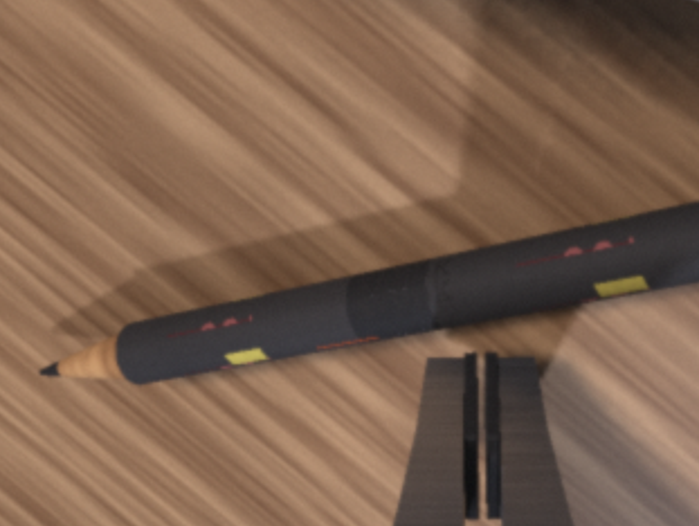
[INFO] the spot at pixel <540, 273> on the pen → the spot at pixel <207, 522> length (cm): 8.2
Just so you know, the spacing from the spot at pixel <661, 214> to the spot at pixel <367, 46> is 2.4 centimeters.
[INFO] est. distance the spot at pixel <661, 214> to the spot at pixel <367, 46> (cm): 2.4
